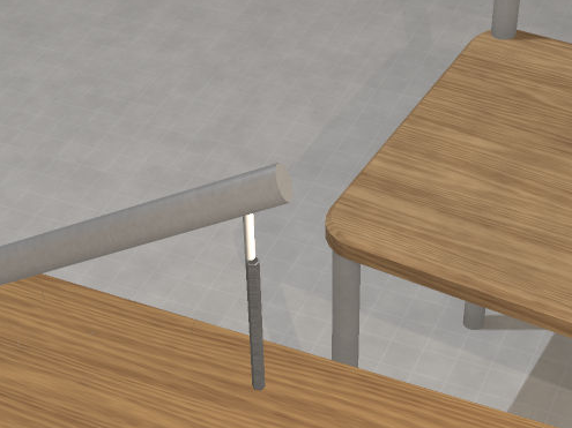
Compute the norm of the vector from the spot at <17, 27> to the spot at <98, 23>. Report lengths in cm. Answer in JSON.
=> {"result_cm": 15}
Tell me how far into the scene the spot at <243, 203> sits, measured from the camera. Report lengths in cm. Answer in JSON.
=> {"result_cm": 27.9}
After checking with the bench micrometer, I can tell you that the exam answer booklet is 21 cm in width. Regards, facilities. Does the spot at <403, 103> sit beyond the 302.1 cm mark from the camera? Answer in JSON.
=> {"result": false}
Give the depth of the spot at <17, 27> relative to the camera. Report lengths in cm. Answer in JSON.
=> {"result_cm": 245.6}
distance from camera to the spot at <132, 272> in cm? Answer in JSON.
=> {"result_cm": 193.2}
